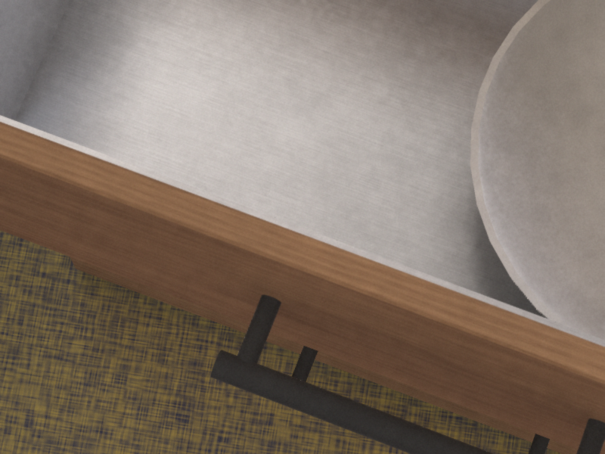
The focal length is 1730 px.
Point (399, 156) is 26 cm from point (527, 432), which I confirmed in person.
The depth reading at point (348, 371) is 93.9 cm.
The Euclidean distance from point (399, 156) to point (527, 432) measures 26 cm.
